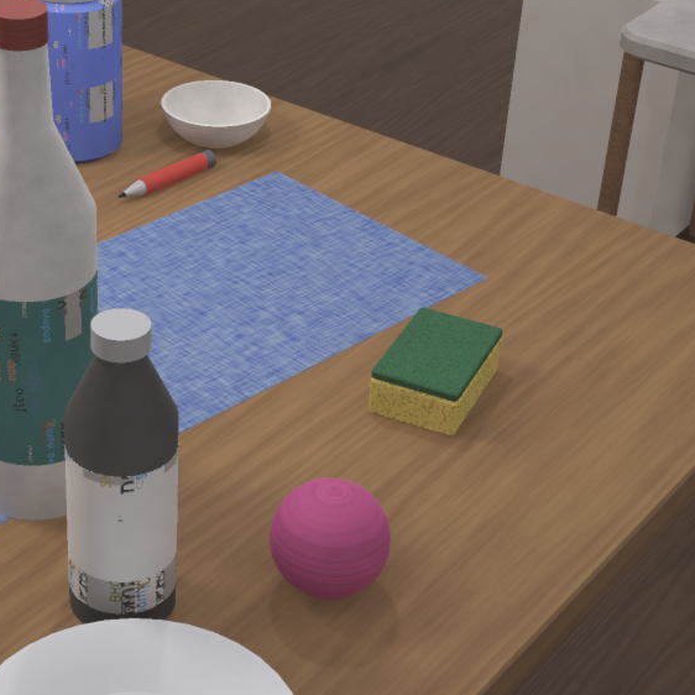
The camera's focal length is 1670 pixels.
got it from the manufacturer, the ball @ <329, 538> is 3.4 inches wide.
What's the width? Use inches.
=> 3.4 inches.
